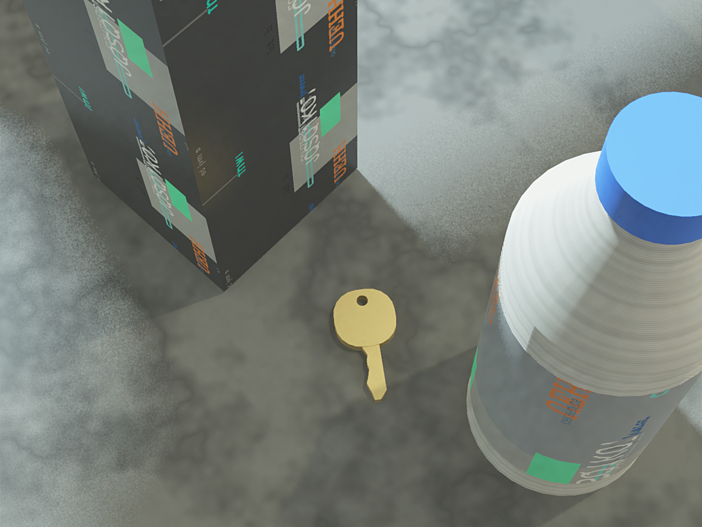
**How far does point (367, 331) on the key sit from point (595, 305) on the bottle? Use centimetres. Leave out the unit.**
14.2

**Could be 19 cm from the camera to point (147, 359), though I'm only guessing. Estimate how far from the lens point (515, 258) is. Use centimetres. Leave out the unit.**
28.8

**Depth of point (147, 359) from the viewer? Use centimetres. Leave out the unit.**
40.3

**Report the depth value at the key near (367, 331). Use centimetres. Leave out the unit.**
40.3

